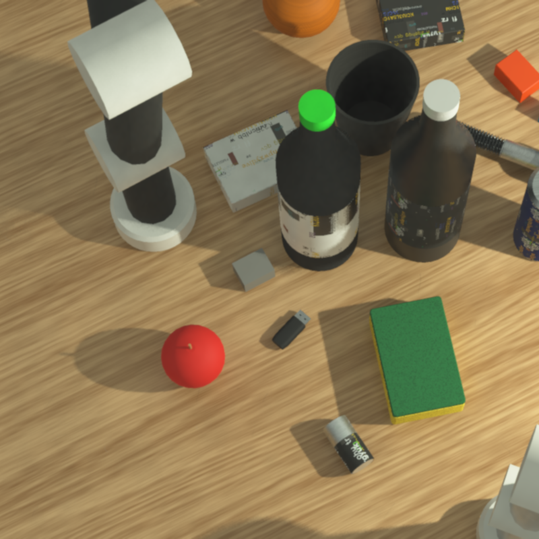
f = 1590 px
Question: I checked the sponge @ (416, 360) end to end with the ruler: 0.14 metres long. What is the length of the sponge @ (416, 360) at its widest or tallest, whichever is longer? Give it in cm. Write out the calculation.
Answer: Actual span ≈ 14.0 cm (as stated)
So the length is 14.0 cm.
